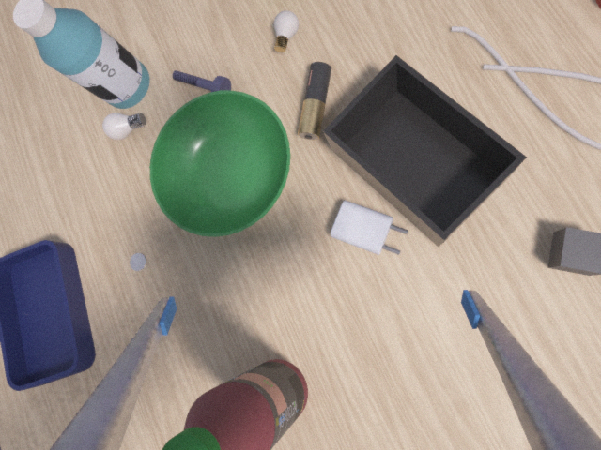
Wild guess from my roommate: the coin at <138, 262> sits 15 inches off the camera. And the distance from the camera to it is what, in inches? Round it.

That's 18 inches.

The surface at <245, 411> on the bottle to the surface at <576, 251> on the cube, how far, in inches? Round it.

roughly 10 inches

